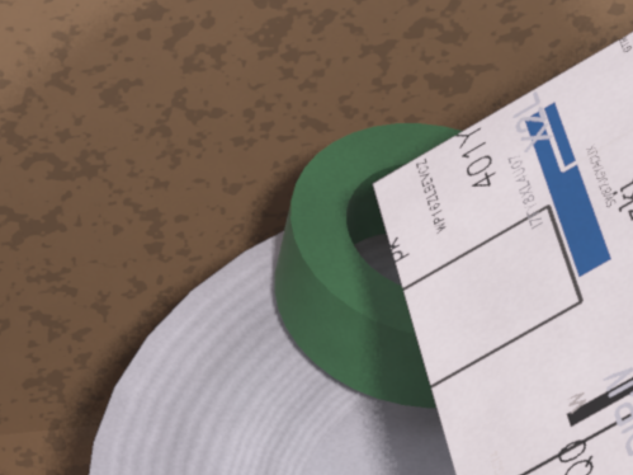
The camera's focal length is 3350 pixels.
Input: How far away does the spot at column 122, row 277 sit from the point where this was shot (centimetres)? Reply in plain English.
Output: Relative to the camera, the spot at column 122, row 277 sits at a depth of 69cm.
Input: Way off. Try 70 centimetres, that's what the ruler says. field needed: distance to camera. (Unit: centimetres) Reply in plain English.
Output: The distance between the lens and the spot at column 122, row 277 is 70cm.
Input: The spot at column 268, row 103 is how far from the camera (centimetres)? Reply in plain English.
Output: The camera is separated from the spot at column 268, row 103 by 67cm.
